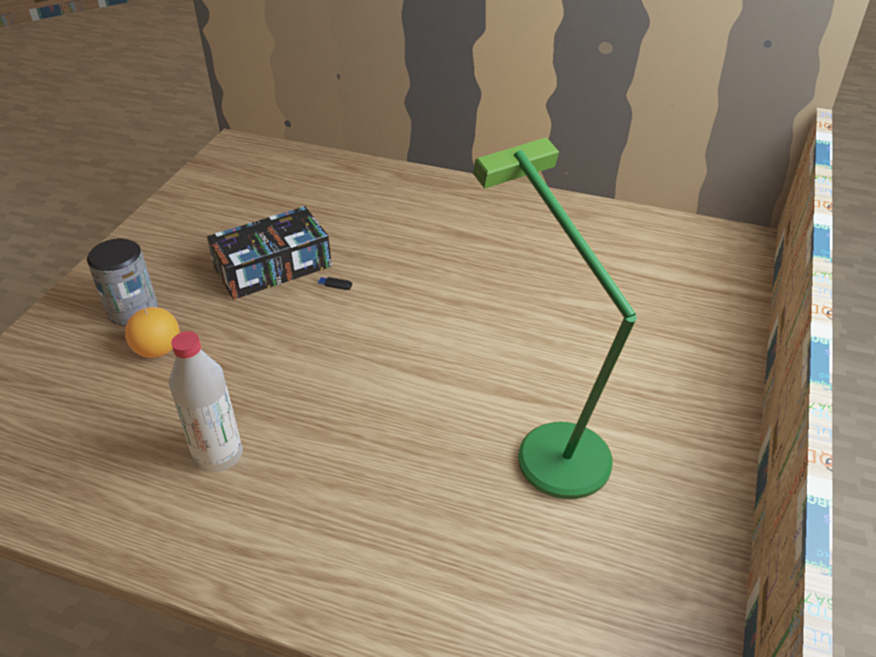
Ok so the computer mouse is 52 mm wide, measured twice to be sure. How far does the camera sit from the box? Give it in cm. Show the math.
True span ~ 10.8 cm
Endpoints: (261, 219), (280, 283)
Apparent span = sqrt((280 - 261)**2 + (283 - 219)**2) = 67 px
Focal length ~ 830 px
Depth = focal length * true span / apparent span = 830 * 10.8 / 67 = 133.8 cm
